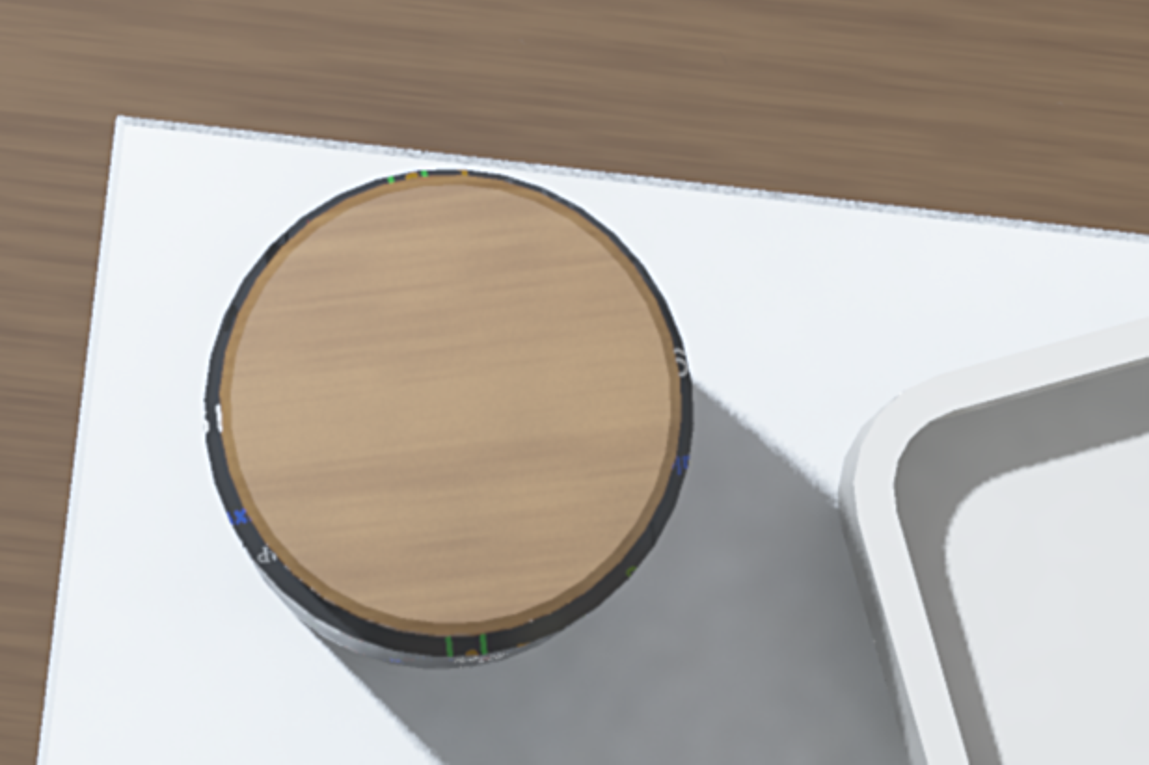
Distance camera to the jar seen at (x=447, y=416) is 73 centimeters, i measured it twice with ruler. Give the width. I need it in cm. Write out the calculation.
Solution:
Distance = 73.0 cm (from the question)
Opposite edges: (240, 543), (653, 285)
Apparent size = √((653 - 240)² + (543 - 285)²) = 487 px
Focal length ≈ 4790 px
Actual size = distance × apparent size / focal length = 73.0 × 487 / 4790 = 7.4 cm
